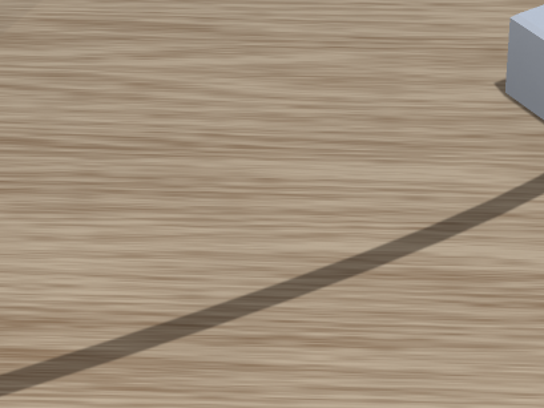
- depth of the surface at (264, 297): 0.636 metres.
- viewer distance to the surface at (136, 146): 0.71 metres.
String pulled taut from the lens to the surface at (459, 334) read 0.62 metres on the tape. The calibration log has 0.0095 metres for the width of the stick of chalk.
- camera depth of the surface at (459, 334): 0.62 metres.
